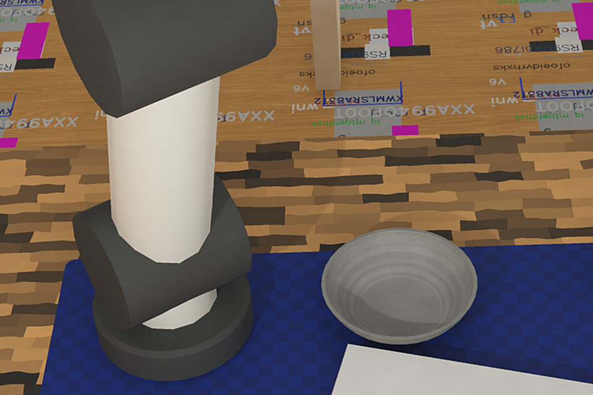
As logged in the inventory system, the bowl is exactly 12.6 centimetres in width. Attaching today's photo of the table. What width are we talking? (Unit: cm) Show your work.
Real span: about 12.6 cm, as given
No estimate is needed, so the answer is 12.6 cm.
